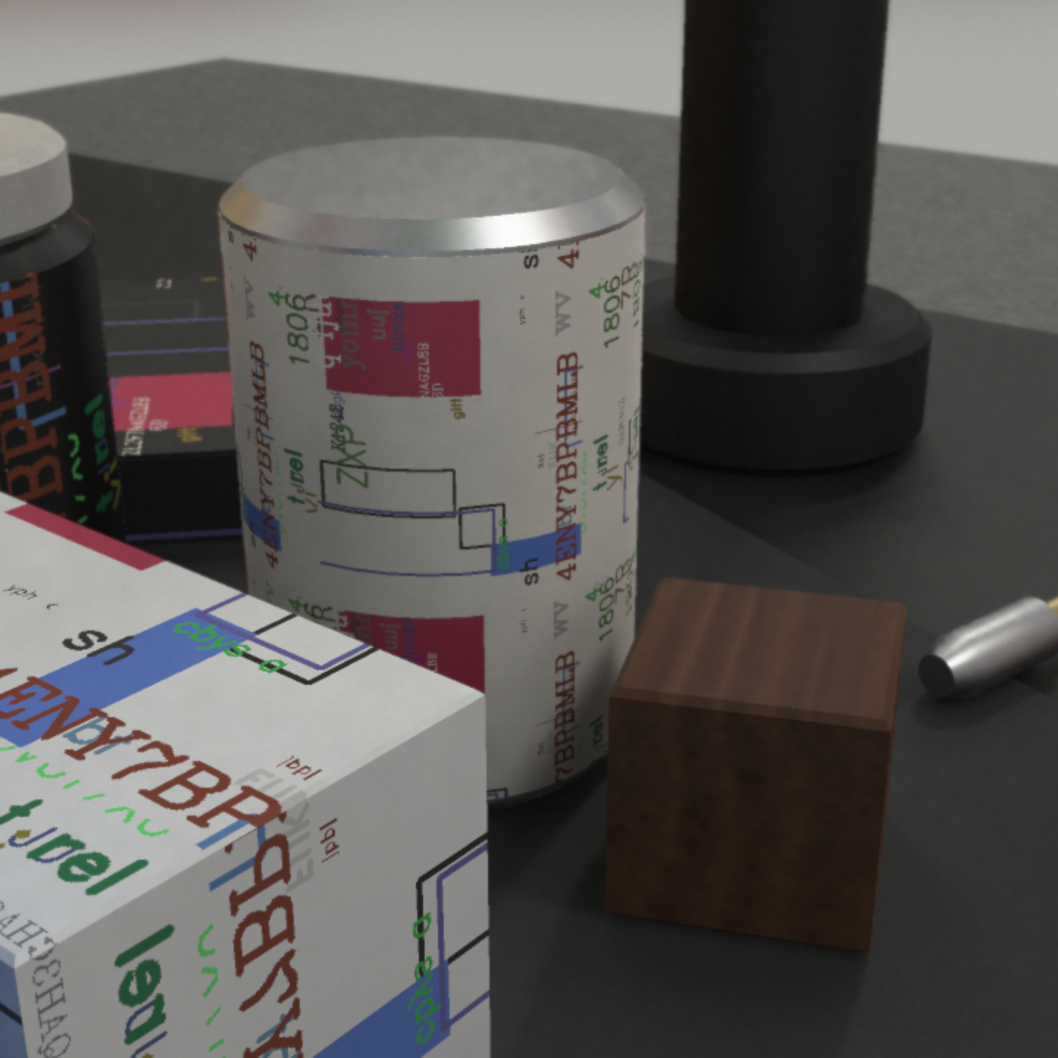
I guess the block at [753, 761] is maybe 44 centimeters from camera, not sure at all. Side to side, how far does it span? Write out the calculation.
Depth ≈ 26.5 cm
Endpoints: (609, 748), (889, 778)
Span in the image = sqrt((889 - 609)^2 + (778 - 748)^2) = 282 px
Focal length ≈ 1710 px
Real span = depth * span in the image / focal length = 26.5 * 282 / 1710 = 4.4 cm
